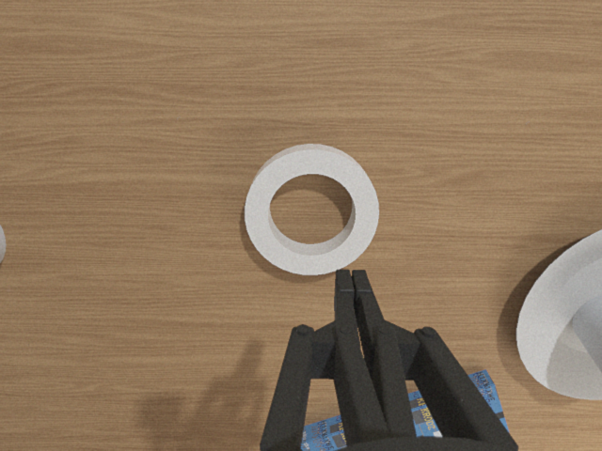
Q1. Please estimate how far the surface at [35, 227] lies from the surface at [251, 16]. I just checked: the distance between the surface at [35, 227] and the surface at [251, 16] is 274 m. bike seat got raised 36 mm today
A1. Roughly 274 mm. The 274 m figure must have the wrong number or unit.

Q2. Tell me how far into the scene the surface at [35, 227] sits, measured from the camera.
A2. 380 mm.

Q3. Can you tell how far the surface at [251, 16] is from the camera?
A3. 315 mm.

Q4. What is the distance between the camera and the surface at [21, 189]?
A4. 366 mm.

